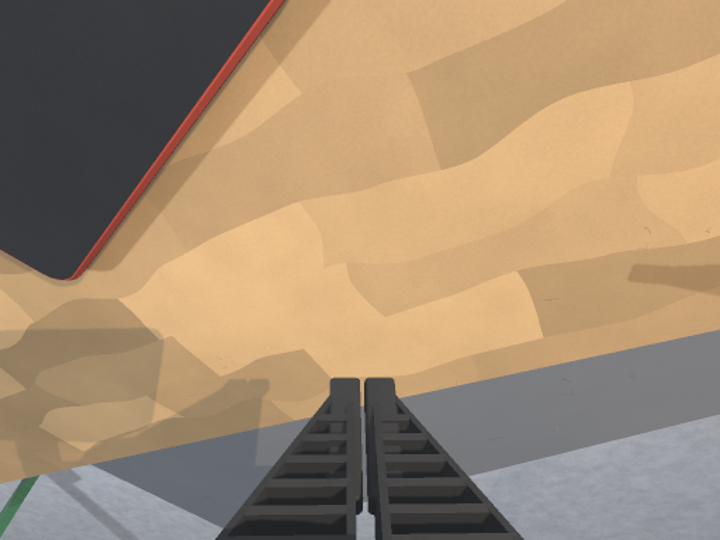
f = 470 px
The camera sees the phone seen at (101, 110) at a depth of 11.9 cm.
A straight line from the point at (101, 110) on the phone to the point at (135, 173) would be 1.8 cm long.
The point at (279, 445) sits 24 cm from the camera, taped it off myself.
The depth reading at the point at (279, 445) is 24 cm.
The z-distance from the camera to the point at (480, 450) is 22.2 cm.
